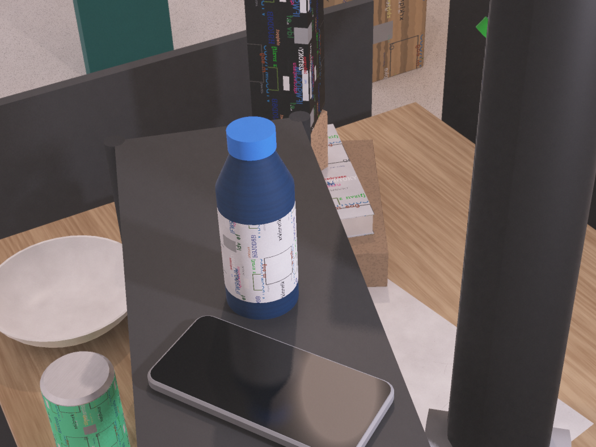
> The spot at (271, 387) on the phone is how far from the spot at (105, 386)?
about 29.4 cm
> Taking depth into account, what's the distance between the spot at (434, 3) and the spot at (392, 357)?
about 302 cm
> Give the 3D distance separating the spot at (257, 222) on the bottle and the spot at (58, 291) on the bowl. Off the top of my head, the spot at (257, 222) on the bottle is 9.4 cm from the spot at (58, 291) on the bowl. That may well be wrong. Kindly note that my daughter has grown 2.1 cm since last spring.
about 58.3 cm
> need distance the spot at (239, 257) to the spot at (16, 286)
about 56.5 cm
